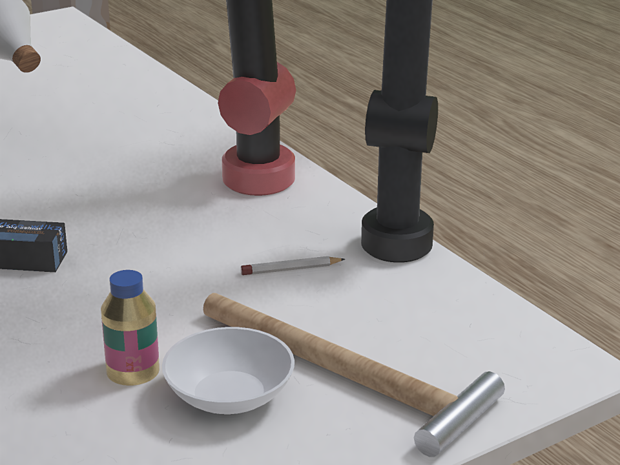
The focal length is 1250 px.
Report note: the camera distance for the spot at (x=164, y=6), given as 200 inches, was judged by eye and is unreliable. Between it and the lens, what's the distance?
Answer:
168.3 inches
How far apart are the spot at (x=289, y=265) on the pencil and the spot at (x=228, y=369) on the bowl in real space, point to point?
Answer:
7.9 inches
